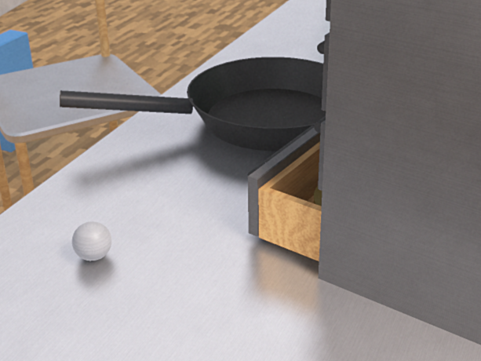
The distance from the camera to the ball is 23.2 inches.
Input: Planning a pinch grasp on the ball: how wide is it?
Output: about 1.2 inches
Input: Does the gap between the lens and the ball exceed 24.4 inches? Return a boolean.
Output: false
